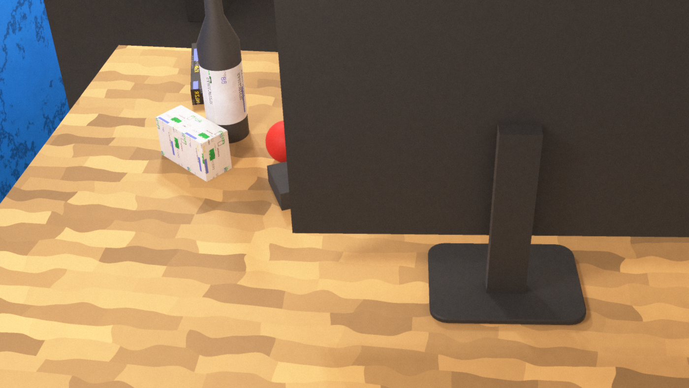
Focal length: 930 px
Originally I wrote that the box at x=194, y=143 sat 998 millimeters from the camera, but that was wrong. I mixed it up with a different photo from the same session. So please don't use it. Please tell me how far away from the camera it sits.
1572 millimeters
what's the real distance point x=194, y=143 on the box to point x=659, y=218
758 millimeters
